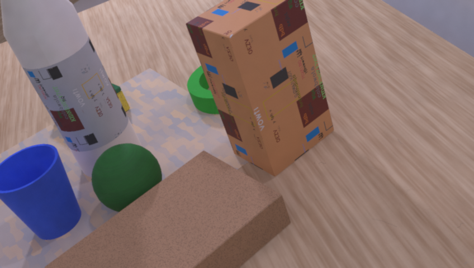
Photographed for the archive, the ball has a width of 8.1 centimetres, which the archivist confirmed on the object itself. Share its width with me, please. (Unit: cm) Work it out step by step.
True span = 8.1 cm (as stated)
So the width is 8.1 cm.
